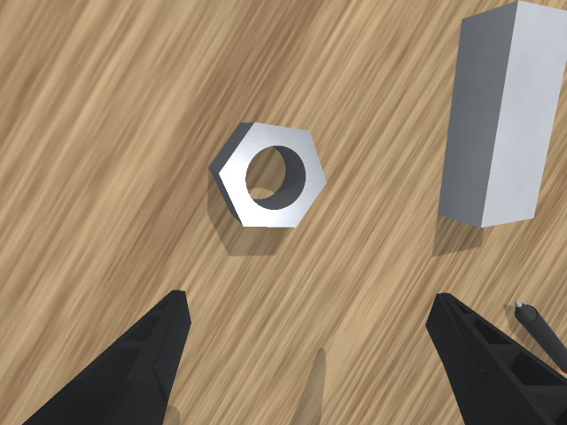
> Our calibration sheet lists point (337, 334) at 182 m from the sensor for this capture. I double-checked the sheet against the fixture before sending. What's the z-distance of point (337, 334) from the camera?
Roughly 182 mm. The 182 m figure must have the wrong number or unit.
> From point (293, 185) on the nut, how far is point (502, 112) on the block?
about 106 mm
